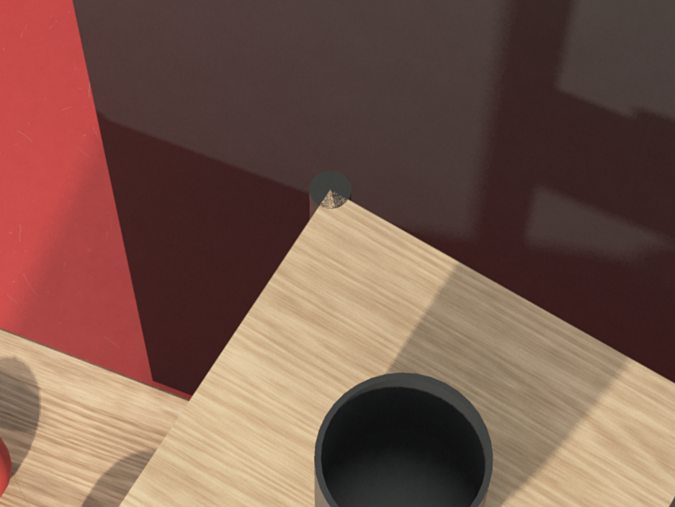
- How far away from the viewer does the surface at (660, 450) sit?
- Around 111.9 cm
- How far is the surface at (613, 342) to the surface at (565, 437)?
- Around 97.9 cm
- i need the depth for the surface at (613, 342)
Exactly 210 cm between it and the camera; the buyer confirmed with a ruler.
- 210 cm
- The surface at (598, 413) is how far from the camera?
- Around 113 cm
